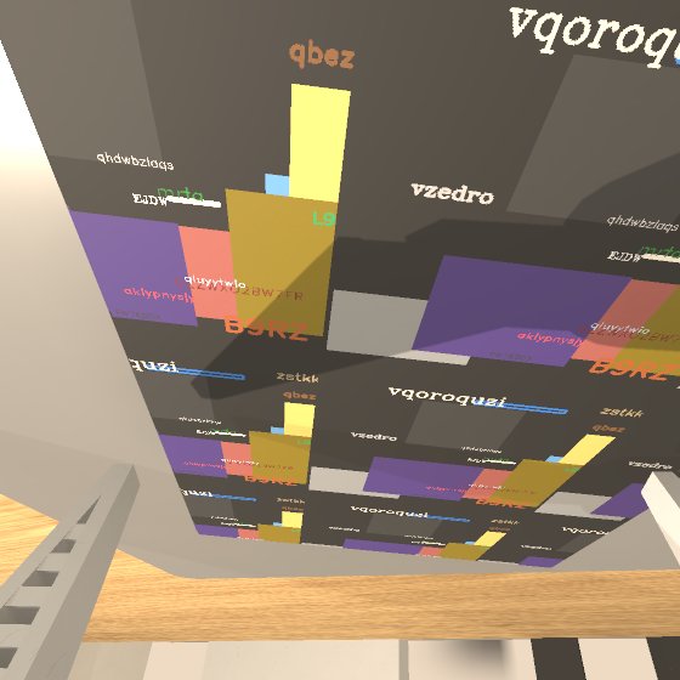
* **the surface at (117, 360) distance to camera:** 5.8 inches
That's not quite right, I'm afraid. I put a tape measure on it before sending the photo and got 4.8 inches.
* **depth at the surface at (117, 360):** 4.8 inches
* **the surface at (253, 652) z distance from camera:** 42.6 inches
